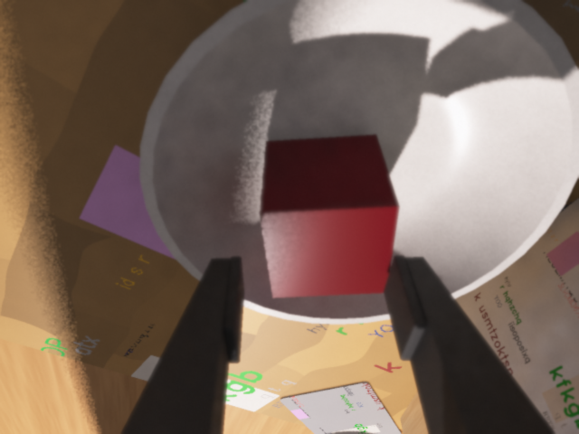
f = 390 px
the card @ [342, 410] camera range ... 0.243 metres.
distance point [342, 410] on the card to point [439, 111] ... 0.201 metres.
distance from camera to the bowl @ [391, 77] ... 0.1 metres.
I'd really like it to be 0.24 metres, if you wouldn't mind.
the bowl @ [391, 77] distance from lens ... 0.1 metres.
